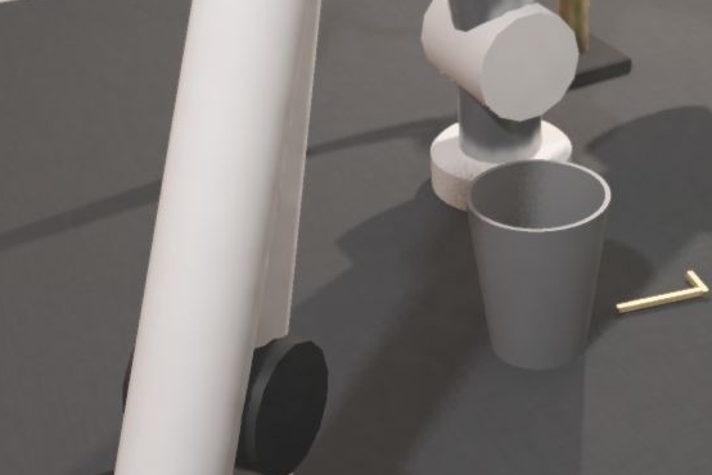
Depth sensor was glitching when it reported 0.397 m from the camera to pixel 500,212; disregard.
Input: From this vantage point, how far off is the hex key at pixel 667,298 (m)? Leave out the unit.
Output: 0.989
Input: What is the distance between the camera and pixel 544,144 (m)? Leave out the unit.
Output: 1.124
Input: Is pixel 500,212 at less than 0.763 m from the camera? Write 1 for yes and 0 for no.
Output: 0
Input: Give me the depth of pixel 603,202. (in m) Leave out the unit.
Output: 0.911
